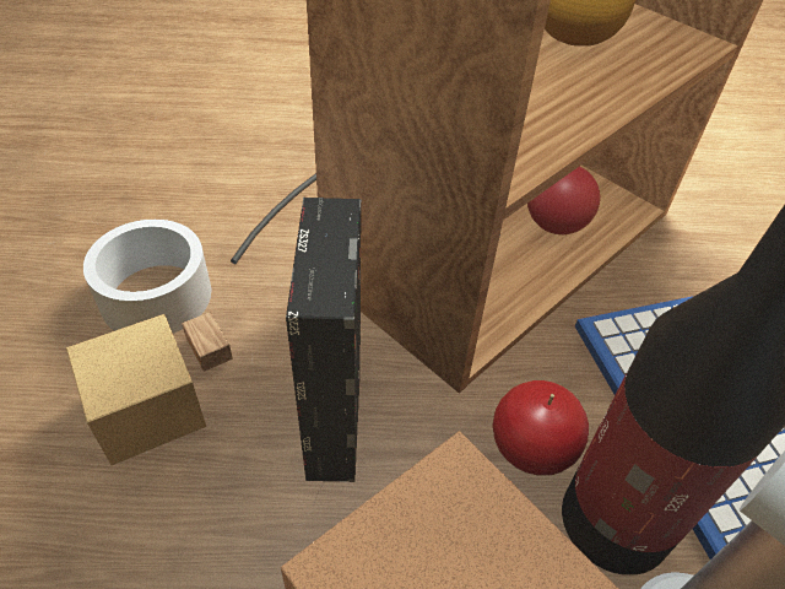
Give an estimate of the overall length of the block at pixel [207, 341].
About 43 mm
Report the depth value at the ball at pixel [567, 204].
About 602 mm
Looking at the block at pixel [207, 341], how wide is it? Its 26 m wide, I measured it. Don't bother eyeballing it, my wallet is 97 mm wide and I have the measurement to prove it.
It looks closer to 26 mm, so I'd double-check that 26 m.
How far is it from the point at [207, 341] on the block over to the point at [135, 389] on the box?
About 88 mm
